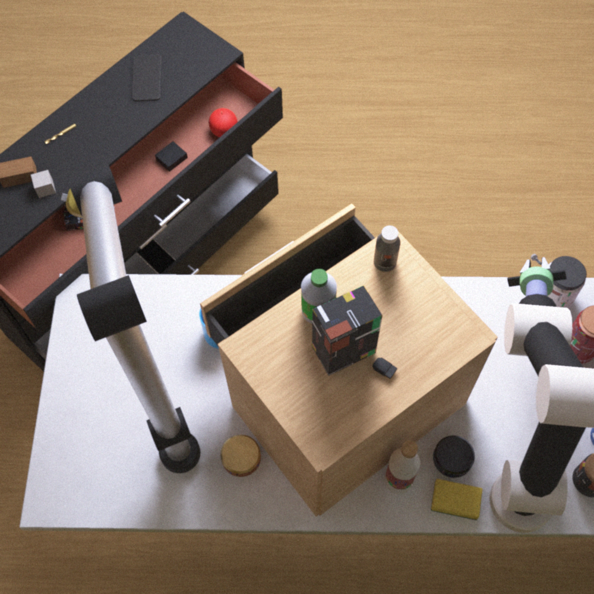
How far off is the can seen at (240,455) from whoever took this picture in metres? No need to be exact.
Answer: It's roughly 1.8 m from the lens.
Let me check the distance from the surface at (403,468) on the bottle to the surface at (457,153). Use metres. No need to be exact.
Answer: ~1.6 m
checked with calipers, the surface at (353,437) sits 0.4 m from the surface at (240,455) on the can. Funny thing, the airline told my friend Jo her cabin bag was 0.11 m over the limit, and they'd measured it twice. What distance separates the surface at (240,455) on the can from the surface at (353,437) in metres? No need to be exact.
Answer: No need to estimate: it's 0.4 m.
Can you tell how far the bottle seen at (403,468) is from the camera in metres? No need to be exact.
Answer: 1.7 m.
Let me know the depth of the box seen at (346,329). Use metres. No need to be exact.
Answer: 1.5 m from the camera.
